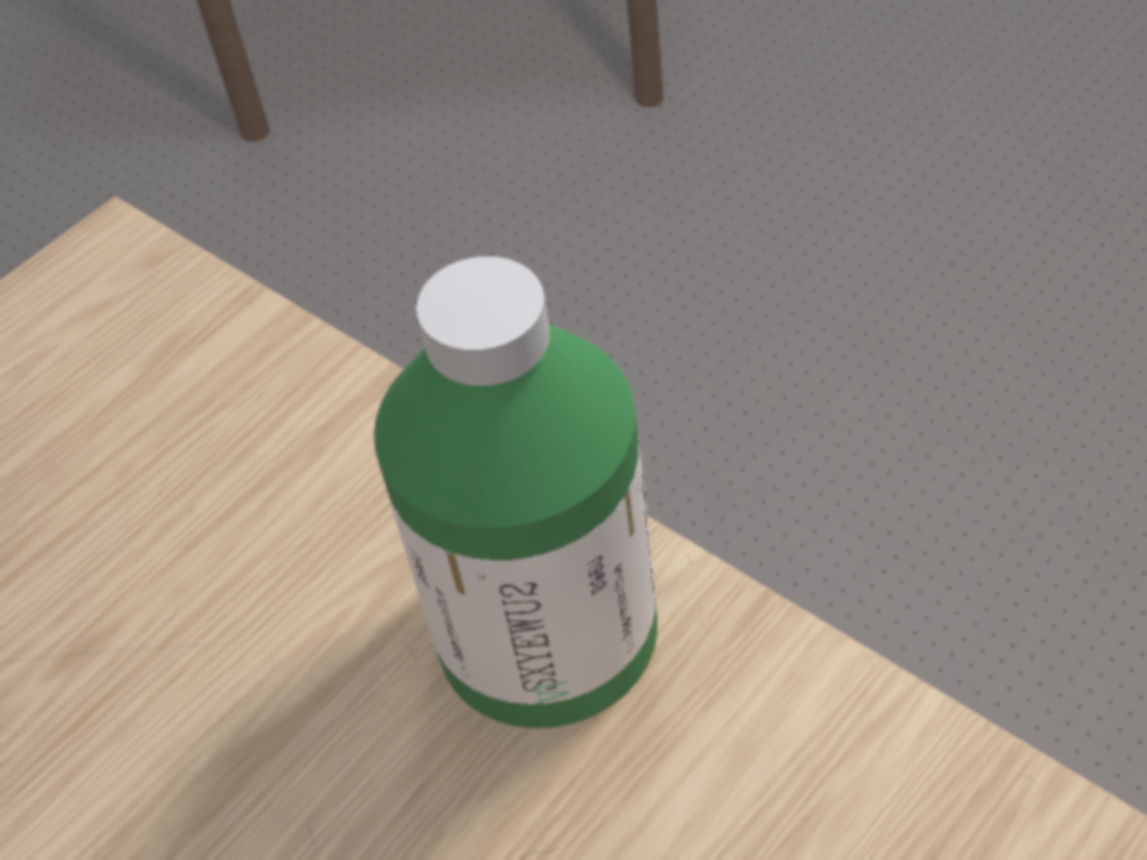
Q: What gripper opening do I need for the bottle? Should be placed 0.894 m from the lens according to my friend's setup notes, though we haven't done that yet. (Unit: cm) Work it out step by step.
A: Distance from the camera ~ 43.0 cm
Edge pixels: (399, 527), (639, 455)
Apparent span = sqrt((639 - 399)**2 + (527 - 455)**2) = 251 px
Focal length ~ 1670 px
Real span = distance from the camera * apparent span / focal length = 43.0 * 251 / 1670 = 6.5 cm
